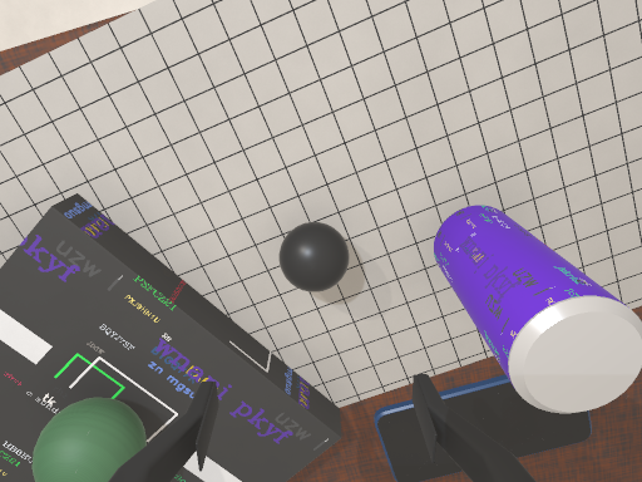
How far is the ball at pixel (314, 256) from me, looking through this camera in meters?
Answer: Roughly 0.26 m
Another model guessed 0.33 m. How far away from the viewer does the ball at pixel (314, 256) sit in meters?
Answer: Roughly 0.26 m
